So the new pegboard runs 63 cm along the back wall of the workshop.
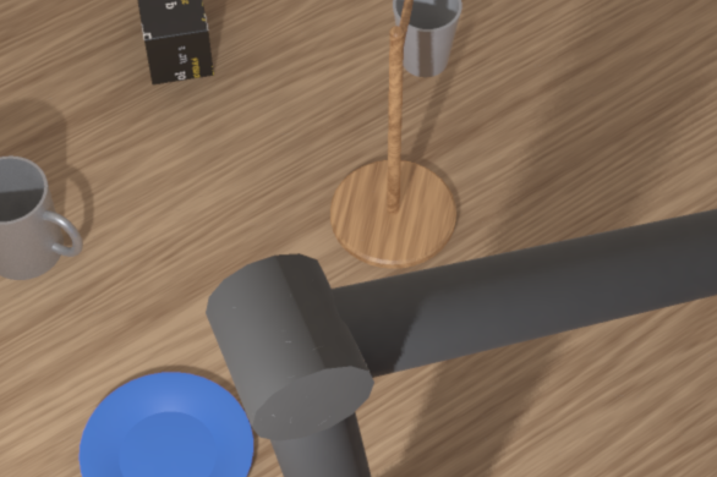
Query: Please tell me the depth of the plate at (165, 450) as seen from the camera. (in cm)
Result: That's 159.9 cm.
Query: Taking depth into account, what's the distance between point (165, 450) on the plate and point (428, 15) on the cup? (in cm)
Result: Estimated: 51.8 cm.
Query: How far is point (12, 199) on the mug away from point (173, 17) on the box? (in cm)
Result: Somewhere around 26.5 cm.
